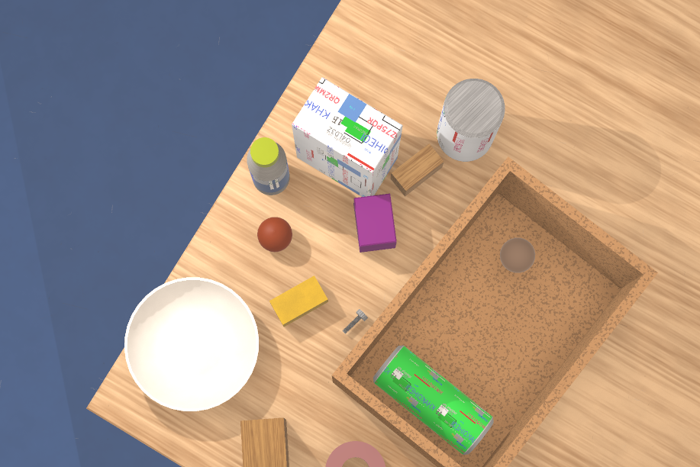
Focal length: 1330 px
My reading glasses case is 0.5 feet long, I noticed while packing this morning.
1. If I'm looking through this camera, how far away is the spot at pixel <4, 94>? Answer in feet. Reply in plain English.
8.1 feet.
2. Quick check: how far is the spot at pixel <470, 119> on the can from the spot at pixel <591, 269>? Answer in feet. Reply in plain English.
Around 0.8 feet, point to point.
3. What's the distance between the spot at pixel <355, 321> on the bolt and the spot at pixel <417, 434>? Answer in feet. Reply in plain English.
0.6 feet
